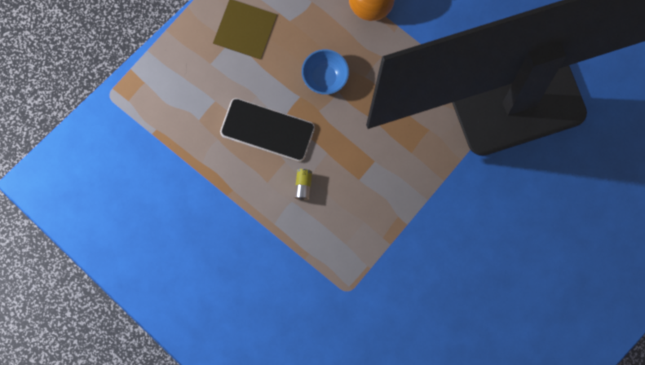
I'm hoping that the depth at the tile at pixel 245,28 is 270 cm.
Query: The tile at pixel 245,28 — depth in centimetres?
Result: ~271 cm
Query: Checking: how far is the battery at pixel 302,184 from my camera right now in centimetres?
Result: ~262 cm
